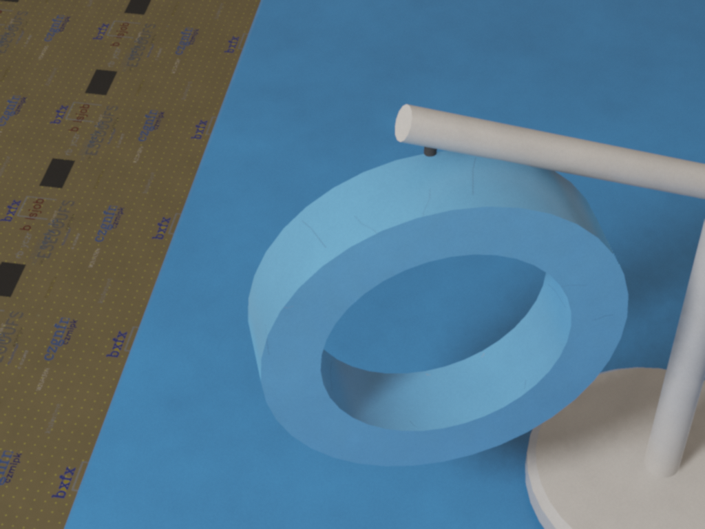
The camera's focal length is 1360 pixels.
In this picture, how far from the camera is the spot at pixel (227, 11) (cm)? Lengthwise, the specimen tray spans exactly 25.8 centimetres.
231 centimetres
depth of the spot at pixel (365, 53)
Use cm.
71.6 centimetres
